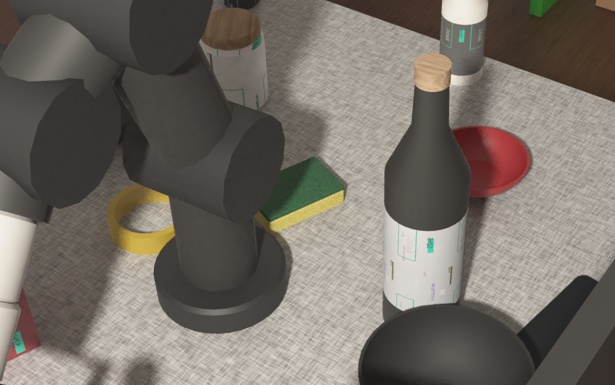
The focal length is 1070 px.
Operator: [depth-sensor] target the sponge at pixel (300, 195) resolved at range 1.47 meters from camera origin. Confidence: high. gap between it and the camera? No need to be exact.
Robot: 1.47 meters
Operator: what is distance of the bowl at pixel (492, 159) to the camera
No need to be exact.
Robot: 1.55 meters
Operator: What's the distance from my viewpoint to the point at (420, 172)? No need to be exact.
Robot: 1.15 meters
